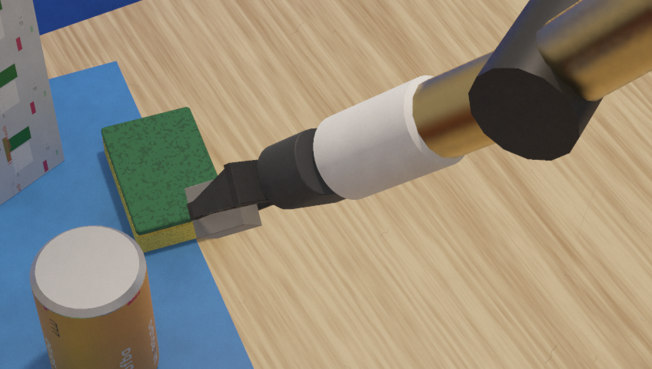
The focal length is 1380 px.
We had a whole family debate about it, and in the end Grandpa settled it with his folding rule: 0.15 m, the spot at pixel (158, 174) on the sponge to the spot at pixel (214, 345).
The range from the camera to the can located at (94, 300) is 0.88 m.
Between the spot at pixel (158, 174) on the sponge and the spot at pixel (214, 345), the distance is 0.15 m.
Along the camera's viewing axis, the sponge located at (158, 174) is 1.07 m out.
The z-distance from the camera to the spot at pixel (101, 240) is 0.92 m.
